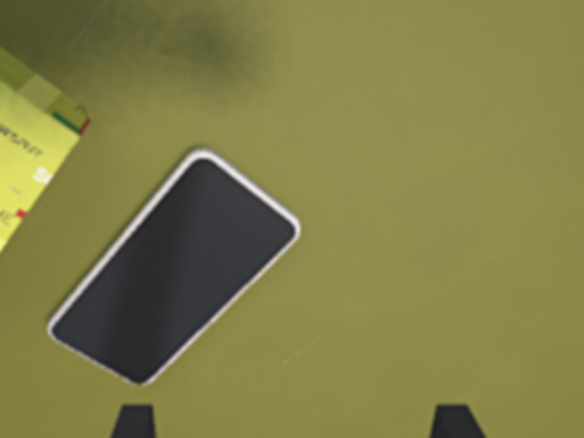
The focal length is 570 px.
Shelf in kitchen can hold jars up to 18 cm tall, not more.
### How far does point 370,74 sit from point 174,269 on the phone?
Straight line: 13.8 cm.

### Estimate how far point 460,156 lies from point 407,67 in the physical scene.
It comes to 5.4 cm.

